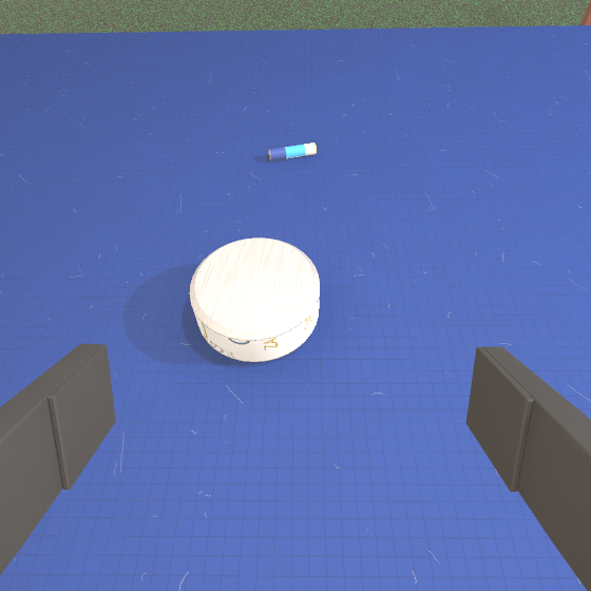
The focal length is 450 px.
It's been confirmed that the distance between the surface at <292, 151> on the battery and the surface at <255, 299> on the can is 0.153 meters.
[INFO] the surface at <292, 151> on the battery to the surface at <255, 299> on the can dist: 0.153 meters
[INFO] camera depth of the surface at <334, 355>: 0.237 meters
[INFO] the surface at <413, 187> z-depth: 0.317 meters
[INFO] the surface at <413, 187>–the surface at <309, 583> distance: 0.246 meters
